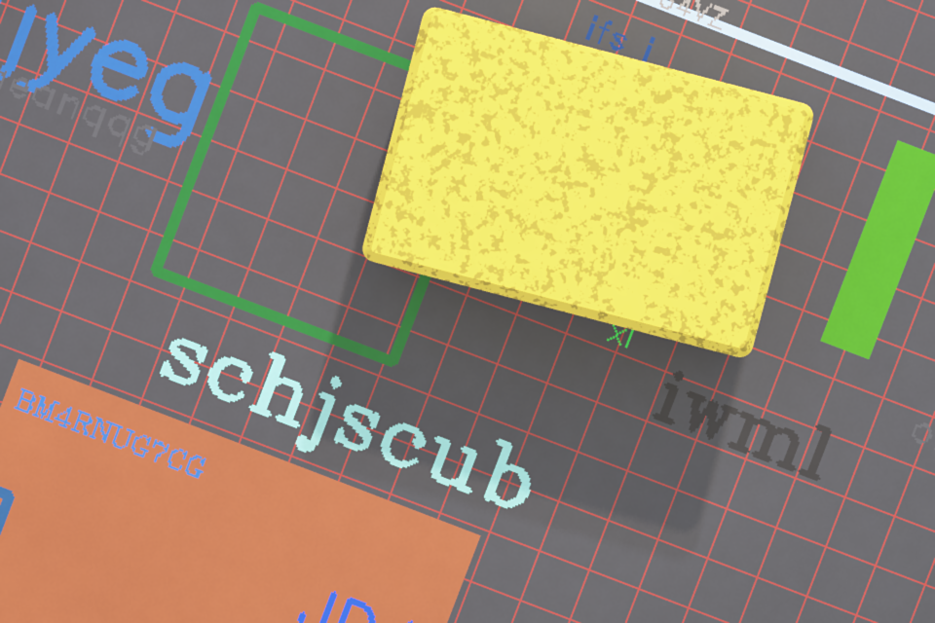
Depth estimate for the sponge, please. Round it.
0.51 m
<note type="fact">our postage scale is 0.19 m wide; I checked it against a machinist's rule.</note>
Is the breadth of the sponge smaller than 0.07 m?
yep
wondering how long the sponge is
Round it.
0.09 m
